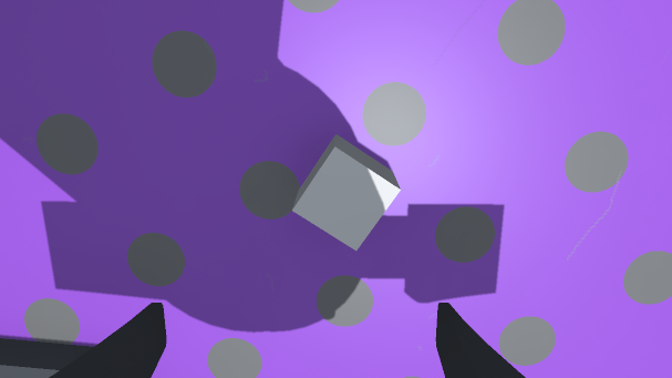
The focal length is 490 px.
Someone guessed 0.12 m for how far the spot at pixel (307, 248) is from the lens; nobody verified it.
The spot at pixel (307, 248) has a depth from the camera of 0.16 m.
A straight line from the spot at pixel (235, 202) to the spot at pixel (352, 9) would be 0.07 m long.
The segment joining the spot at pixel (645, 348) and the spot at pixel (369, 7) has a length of 0.15 m.
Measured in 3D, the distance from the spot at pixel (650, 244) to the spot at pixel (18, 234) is 0.21 m.
